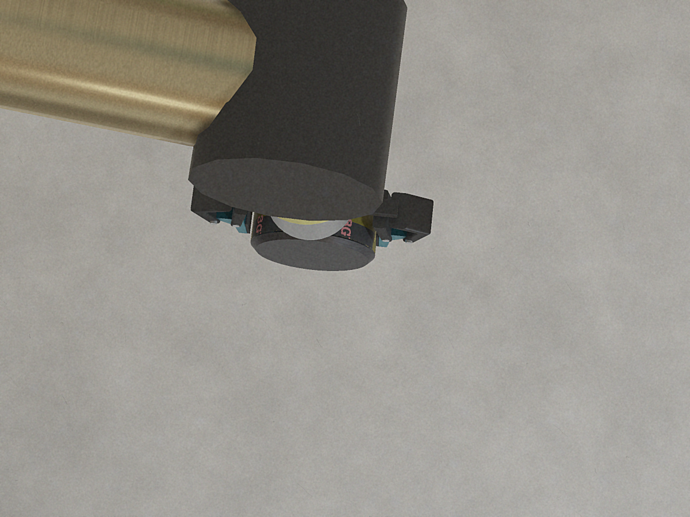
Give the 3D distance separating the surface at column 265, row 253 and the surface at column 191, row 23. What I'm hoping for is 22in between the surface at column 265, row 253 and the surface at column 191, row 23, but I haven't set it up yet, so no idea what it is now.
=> That's roughly 12.7in.
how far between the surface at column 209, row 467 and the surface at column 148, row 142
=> Close to 11.6in.
